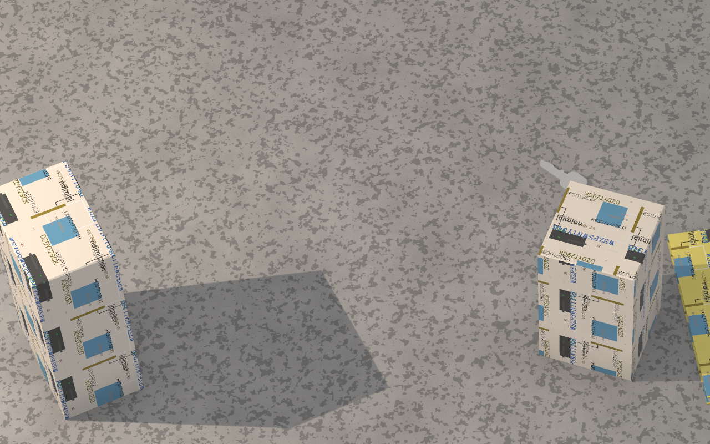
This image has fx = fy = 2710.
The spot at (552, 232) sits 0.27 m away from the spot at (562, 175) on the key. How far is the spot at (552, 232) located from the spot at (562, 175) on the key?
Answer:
0.27 m
